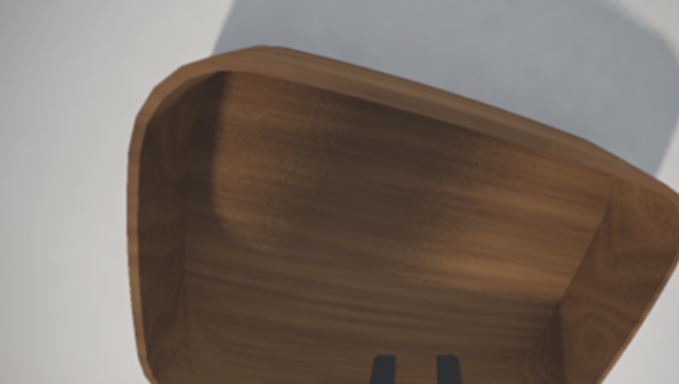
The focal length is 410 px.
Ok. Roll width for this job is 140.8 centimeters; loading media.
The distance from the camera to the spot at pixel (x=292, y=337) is 21.6 centimeters.
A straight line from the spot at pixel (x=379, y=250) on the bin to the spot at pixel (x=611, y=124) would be 13.5 centimeters long.
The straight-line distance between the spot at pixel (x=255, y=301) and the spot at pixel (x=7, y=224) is 16.3 centimeters.
